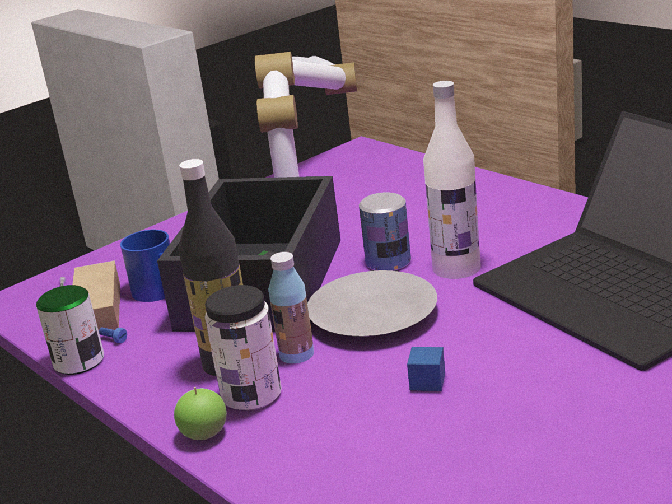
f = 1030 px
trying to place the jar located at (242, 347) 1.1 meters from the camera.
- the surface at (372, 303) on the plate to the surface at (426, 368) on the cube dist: 0.25 meters
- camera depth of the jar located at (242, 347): 1.29 meters
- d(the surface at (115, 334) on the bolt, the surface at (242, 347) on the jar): 0.31 meters
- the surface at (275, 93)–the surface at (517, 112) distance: 0.89 meters
